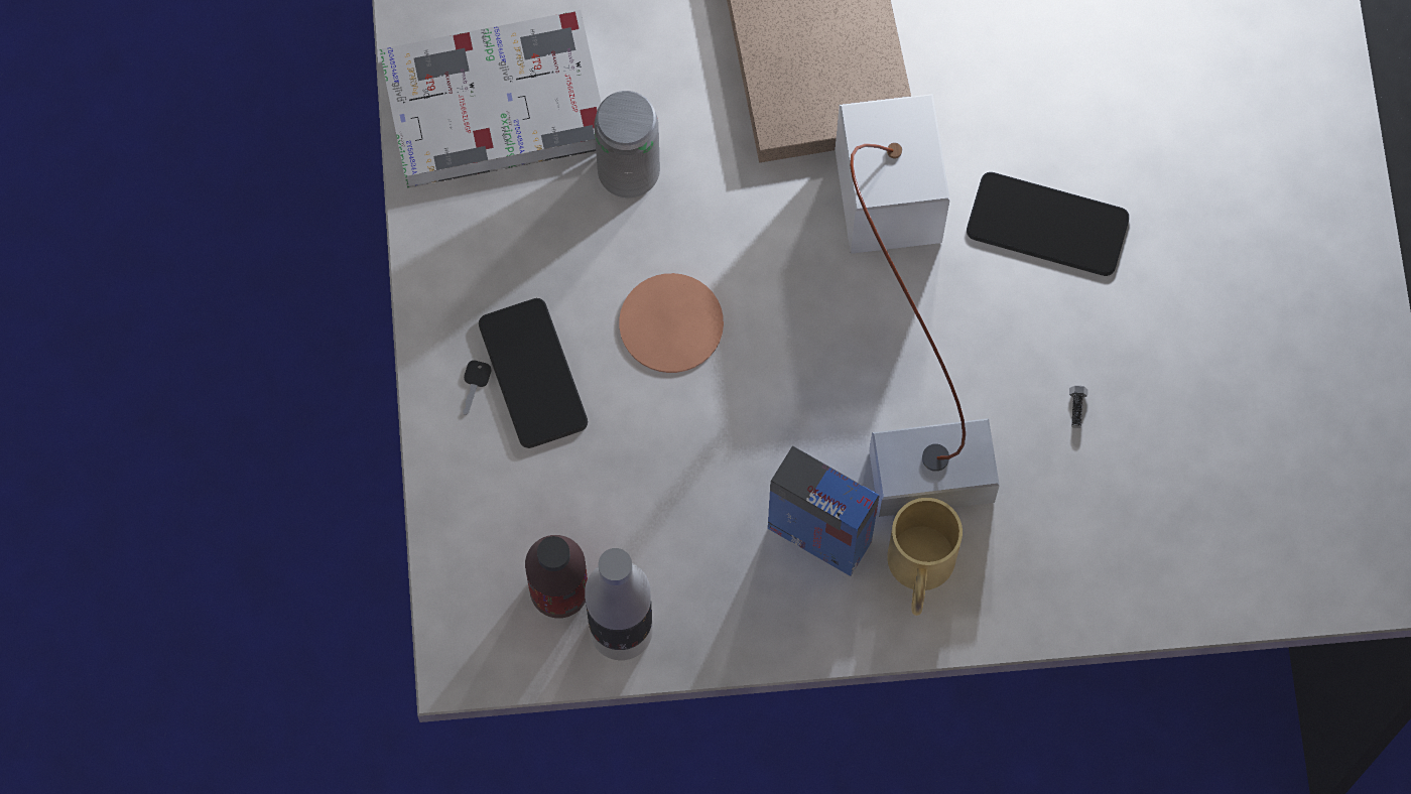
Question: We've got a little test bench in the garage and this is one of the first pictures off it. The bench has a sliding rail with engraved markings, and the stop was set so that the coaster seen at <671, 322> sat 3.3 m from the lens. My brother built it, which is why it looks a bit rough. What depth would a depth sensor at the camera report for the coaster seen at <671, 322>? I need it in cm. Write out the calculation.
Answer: Depth = 330.0 cm (as stated)
No estimate is needed, so the answer is 330.0 cm.
